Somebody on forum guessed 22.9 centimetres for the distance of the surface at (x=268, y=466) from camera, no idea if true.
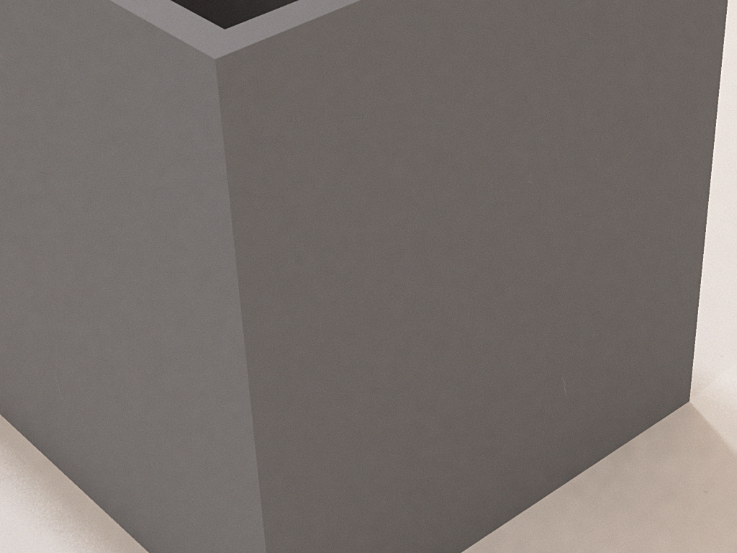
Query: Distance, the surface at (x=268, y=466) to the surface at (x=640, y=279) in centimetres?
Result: 16.2
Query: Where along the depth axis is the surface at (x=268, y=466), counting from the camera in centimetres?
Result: 47.4
